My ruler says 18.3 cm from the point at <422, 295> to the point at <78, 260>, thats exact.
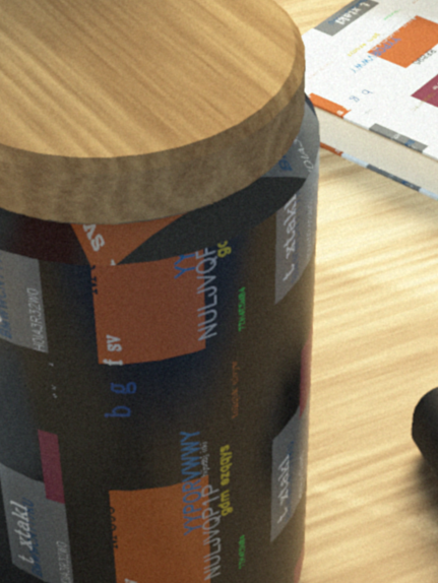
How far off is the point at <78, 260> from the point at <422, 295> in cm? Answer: 18.3 cm
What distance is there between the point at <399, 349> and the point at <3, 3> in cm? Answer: 16.4 cm
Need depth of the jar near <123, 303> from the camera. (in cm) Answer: 24.6 cm
